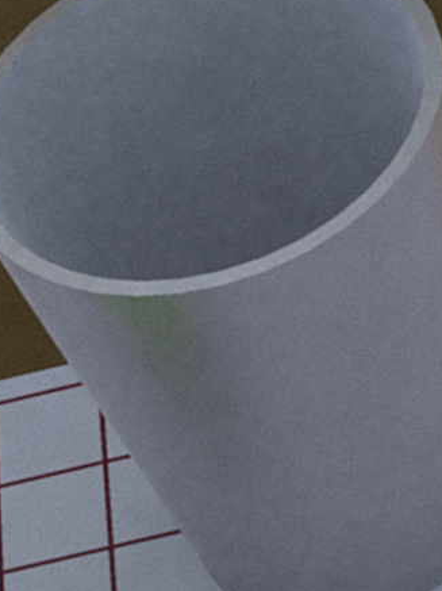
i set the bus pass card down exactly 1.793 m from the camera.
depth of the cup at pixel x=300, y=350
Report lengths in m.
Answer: 0.623
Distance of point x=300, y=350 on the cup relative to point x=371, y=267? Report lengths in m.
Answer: 0.018
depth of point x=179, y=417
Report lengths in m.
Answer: 0.638
